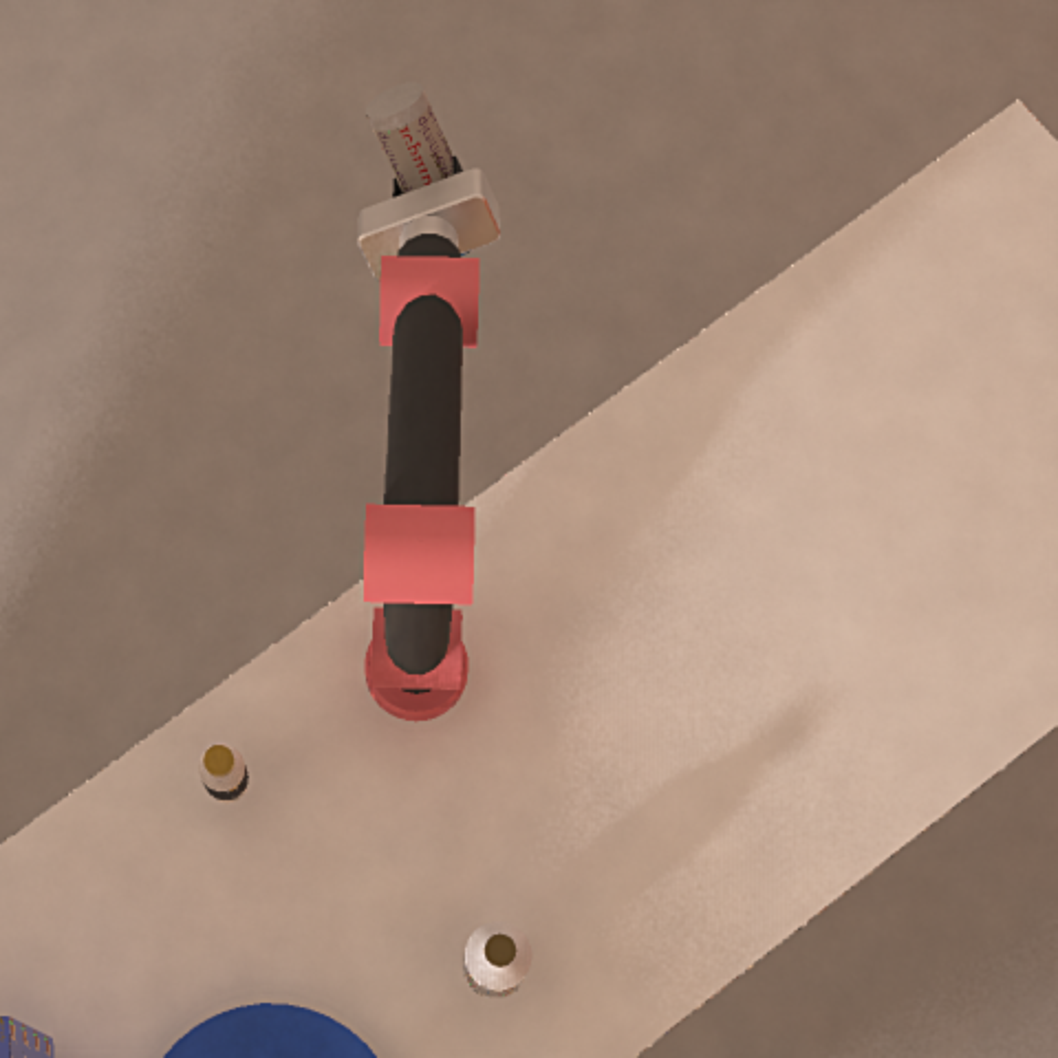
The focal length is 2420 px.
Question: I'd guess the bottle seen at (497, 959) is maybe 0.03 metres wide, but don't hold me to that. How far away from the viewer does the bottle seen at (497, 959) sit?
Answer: 2.27 metres

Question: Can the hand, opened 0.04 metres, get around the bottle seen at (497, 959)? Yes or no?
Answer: No

